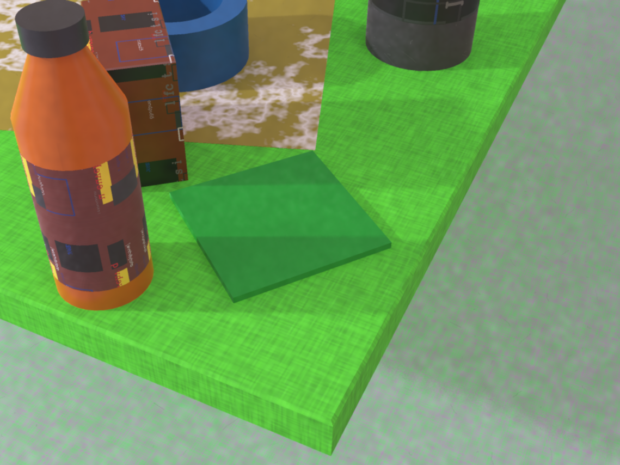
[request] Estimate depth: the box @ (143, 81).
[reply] That's 47.7 centimetres.
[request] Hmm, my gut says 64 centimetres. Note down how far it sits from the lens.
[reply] I'd say 47.7 centimetres.
